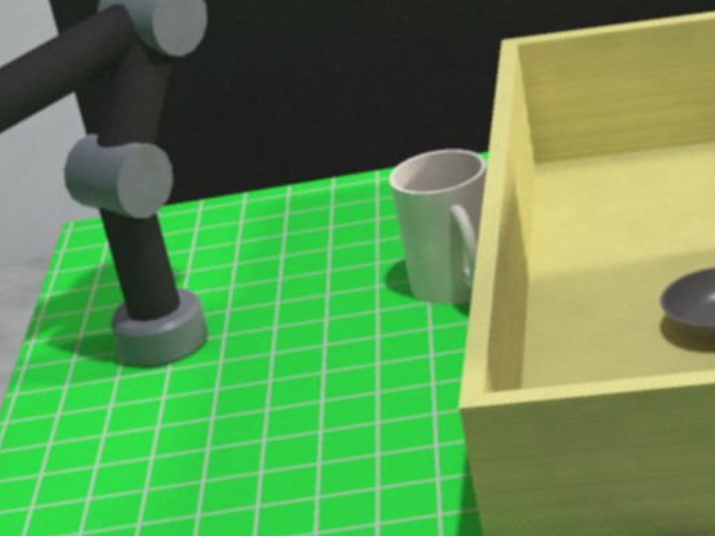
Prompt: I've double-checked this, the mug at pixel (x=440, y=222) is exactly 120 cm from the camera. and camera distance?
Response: 120 cm

